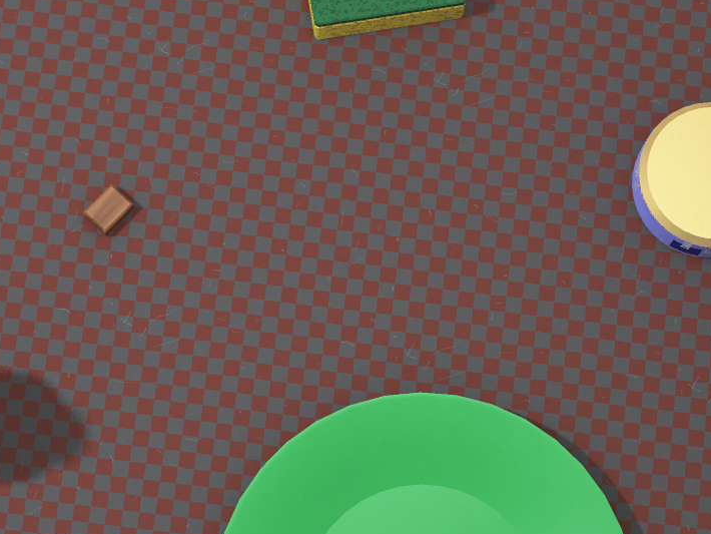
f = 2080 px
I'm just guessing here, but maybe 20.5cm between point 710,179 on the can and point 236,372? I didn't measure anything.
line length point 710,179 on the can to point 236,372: 29cm.
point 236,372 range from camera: 118.9cm.
